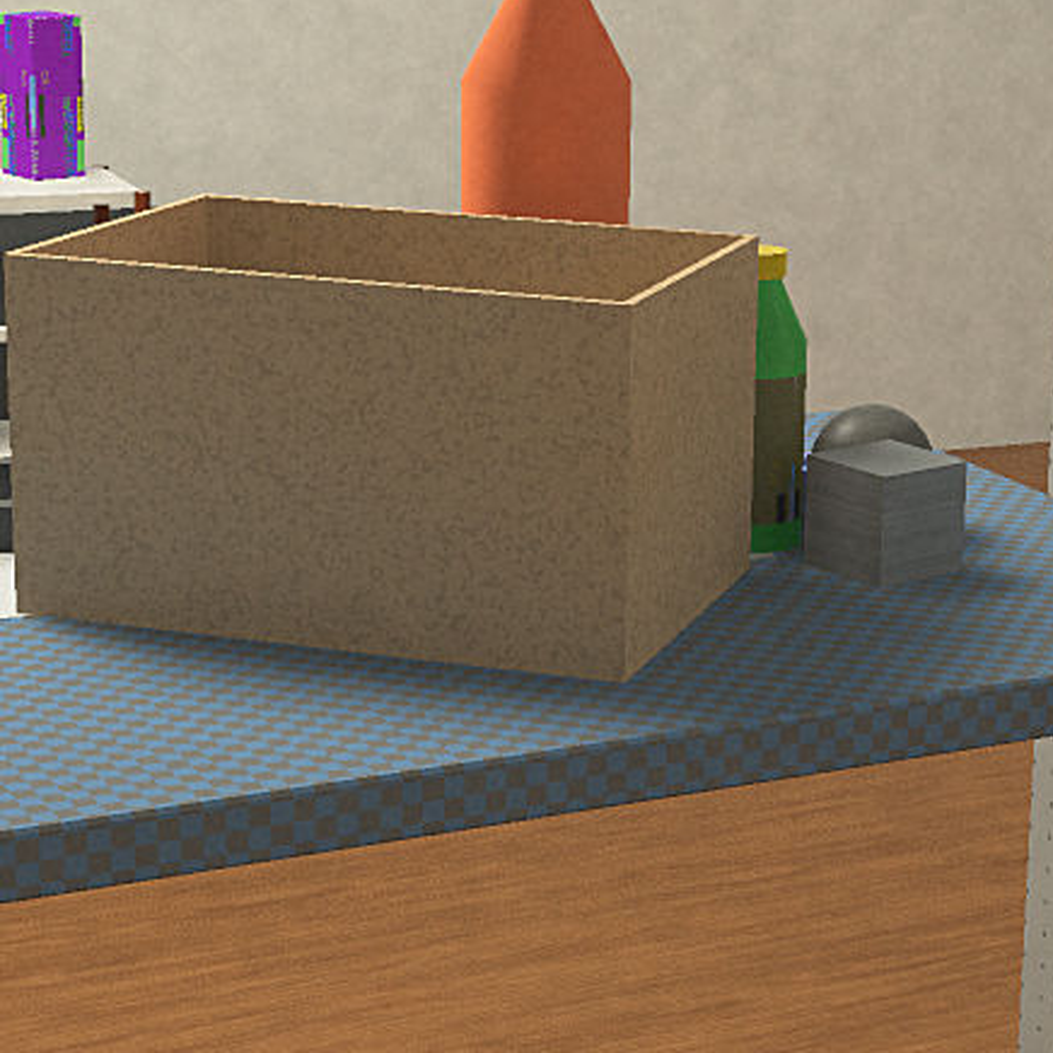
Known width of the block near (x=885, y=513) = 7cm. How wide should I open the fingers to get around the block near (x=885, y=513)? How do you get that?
Actual size ≈ 7.0 cm, as given
No estimate is needed, so the answer is 7.0 cm.
